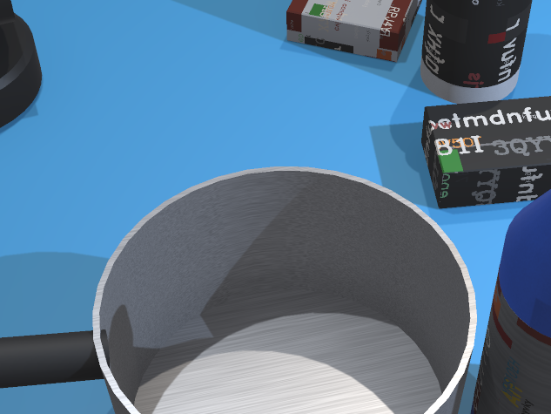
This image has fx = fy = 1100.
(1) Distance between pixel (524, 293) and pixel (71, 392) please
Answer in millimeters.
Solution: Roughly 252 millimetres.
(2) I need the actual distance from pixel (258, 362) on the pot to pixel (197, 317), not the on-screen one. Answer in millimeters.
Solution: Roughly 45 millimetres.
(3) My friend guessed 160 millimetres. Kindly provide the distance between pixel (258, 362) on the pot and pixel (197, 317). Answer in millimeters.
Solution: Roughly 45 millimetres.
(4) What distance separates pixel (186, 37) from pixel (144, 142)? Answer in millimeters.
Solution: Roughly 105 millimetres.
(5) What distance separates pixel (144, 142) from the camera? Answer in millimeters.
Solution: Roughly 697 millimetres.
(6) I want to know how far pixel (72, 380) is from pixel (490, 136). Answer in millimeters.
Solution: Roughly 298 millimetres.
